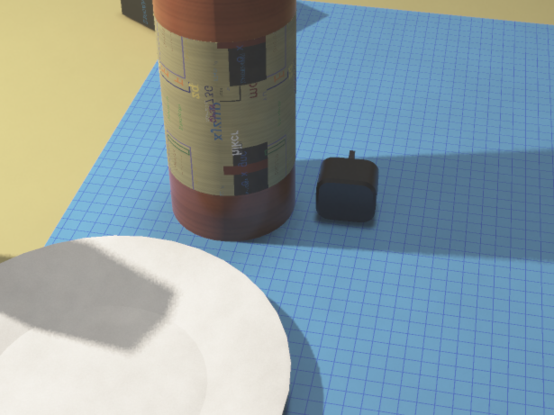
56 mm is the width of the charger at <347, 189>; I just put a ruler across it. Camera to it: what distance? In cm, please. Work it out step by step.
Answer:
True size ≈ 5.6 cm (as stated)
Edges: (317, 182), (377, 188)
Size in the image = √((377 − 317)² + (188 − 182)²) = 60 px
Focal length ≈ 950 px
Distance from the camera = focal length × true size ÷ size in the image = 950 × 5.6 ÷ 60 = 88.7 cm
